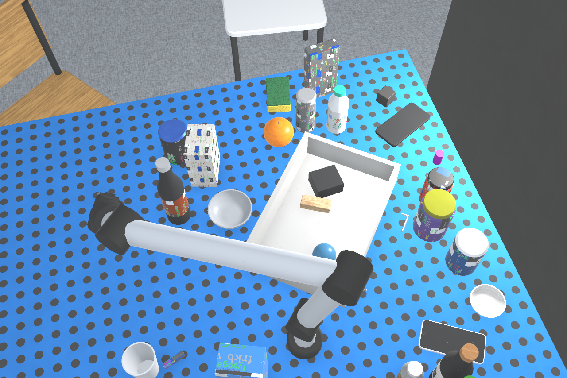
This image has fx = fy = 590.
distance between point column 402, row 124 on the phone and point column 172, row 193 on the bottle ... 0.67 metres
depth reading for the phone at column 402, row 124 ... 1.61 metres
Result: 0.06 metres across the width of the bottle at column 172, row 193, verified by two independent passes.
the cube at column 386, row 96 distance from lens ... 1.67 metres
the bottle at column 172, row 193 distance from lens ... 1.38 metres
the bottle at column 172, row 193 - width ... 0.06 metres
